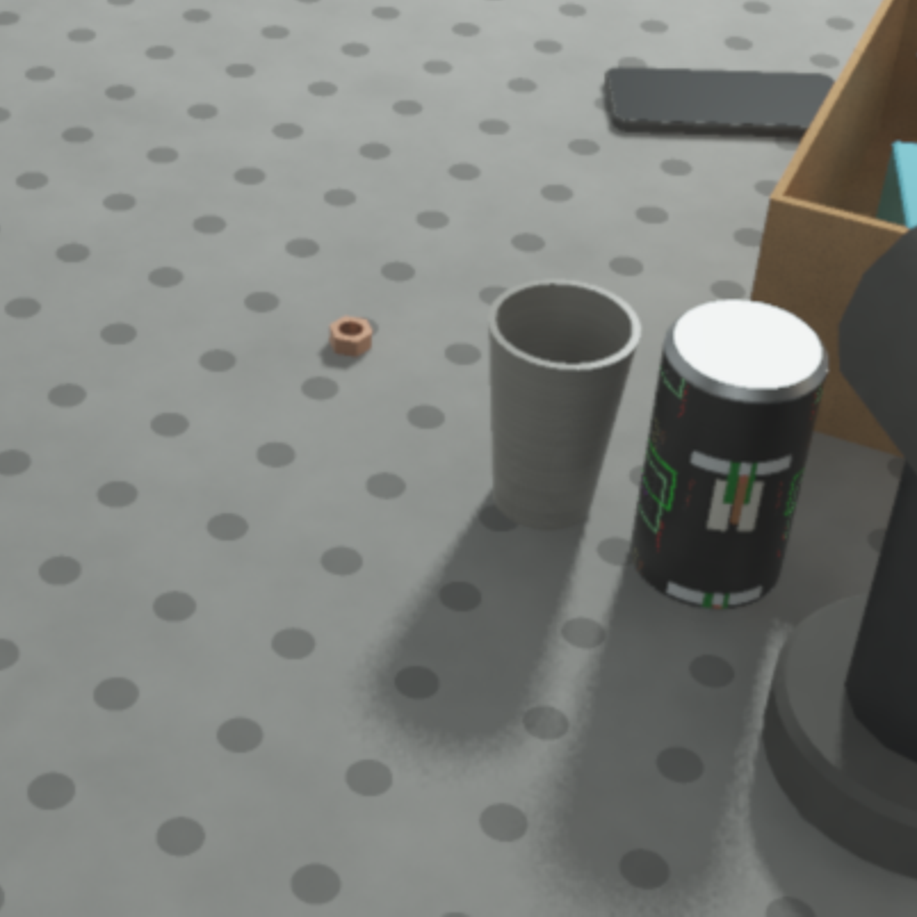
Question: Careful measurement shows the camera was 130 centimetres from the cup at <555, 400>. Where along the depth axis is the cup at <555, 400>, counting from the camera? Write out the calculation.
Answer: Depth = 130.0 cm, as given
Answer: 130.0 cm
